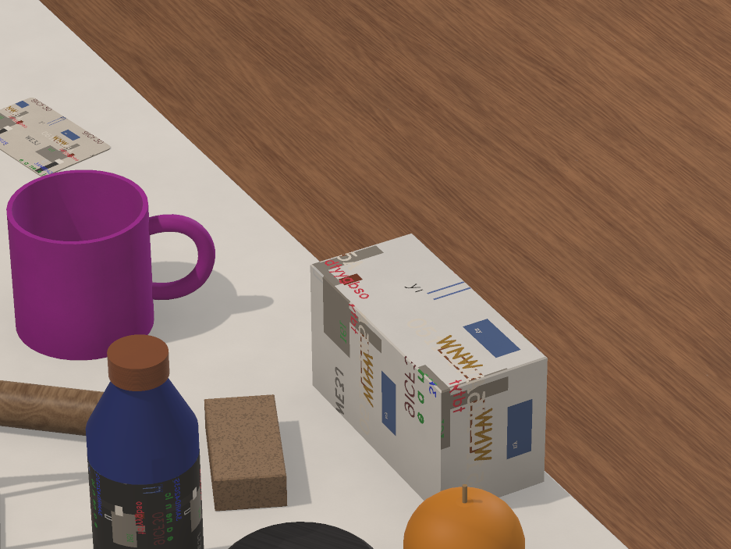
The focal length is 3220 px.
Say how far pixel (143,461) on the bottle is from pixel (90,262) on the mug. approx. 24 centimetres
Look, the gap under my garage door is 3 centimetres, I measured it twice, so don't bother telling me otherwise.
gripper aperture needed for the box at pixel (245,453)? approx. 4 centimetres
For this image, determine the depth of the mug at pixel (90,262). approx. 179 centimetres
